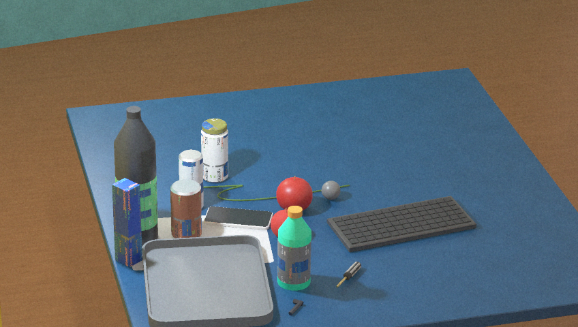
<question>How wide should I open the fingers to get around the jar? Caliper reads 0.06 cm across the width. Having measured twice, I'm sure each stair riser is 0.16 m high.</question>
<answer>I think there's been a mix-up: it looks like 0.06 m, not 0.06 cm.</answer>
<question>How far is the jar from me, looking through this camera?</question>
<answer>approximately 4.06 m</answer>
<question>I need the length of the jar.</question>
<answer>approximately 0.15 m</answer>
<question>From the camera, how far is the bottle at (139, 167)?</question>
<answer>approximately 3.76 m</answer>
